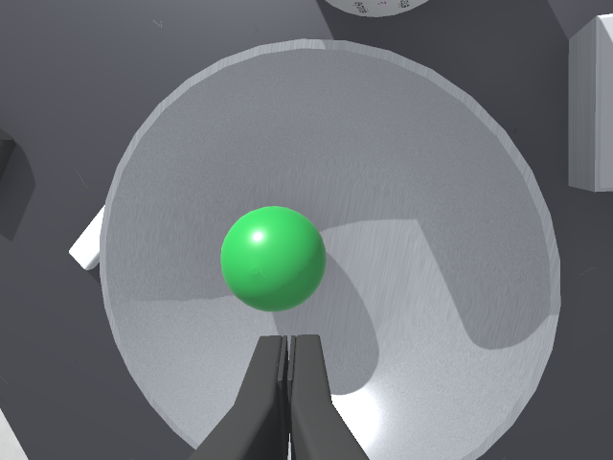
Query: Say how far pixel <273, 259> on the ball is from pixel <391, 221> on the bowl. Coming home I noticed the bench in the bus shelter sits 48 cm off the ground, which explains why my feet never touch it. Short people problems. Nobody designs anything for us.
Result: 5.7 cm
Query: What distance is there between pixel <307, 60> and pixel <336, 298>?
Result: 10.2 cm
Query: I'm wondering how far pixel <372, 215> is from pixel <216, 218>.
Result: 7 cm
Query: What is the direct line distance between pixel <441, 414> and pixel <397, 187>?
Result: 9.1 cm
